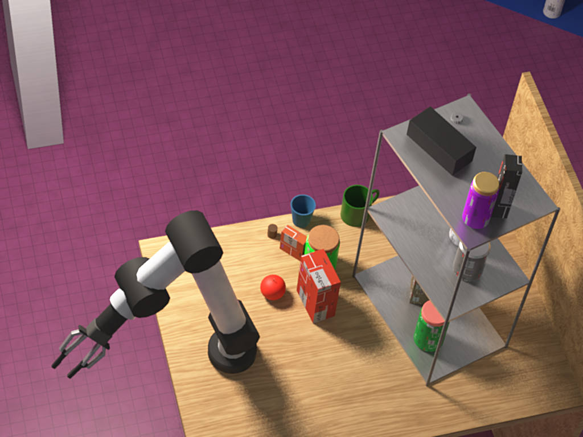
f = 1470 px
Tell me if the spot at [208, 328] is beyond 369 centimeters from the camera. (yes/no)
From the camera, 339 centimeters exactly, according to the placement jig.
no

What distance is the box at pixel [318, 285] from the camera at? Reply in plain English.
The camera is separated from the box at pixel [318, 285] by 330 centimeters.

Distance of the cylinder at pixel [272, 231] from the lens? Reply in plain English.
Along the camera's viewing axis, the cylinder at pixel [272, 231] is 352 centimeters out.

